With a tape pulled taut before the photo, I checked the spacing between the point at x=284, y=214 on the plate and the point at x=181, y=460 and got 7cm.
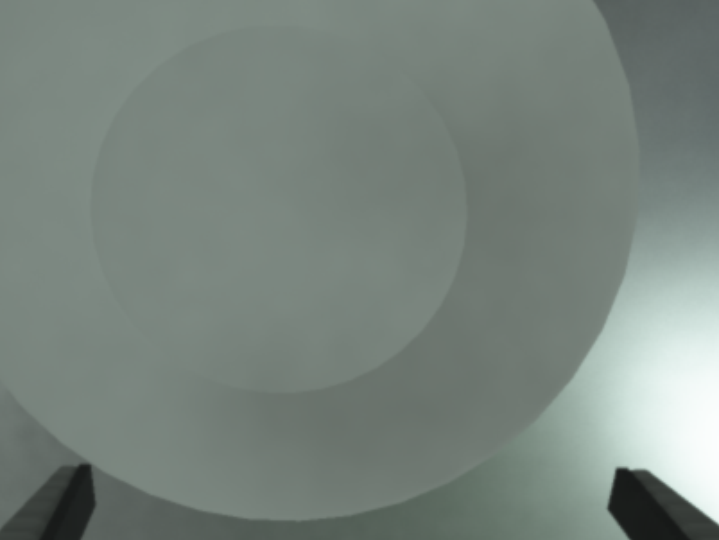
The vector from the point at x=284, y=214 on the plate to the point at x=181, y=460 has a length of 7cm.
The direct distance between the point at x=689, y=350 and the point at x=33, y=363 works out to 16.4cm.
